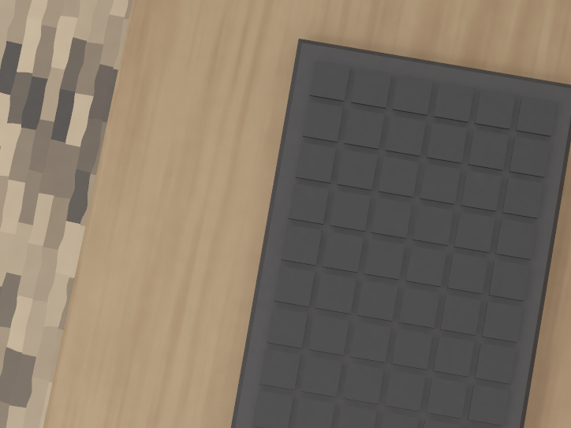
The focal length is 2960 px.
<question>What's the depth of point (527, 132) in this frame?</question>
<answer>1.34m.</answer>
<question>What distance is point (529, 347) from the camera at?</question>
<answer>1.33m.</answer>
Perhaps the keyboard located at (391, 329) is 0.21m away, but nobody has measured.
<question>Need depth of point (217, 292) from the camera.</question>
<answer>1.35m.</answer>
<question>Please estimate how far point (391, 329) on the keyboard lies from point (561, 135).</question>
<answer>0.12m.</answer>
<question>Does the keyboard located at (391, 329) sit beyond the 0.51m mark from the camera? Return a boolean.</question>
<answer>True</answer>
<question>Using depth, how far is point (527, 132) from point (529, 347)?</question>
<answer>0.1m.</answer>
